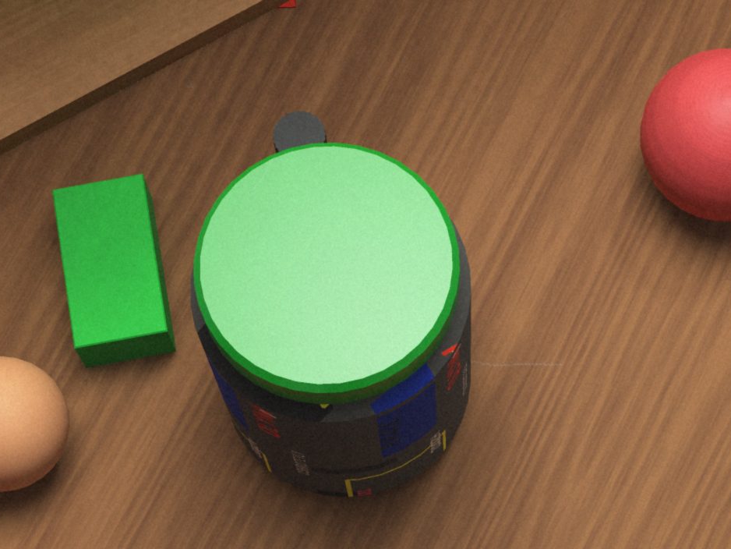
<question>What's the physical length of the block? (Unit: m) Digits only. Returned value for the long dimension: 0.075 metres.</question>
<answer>0.075</answer>
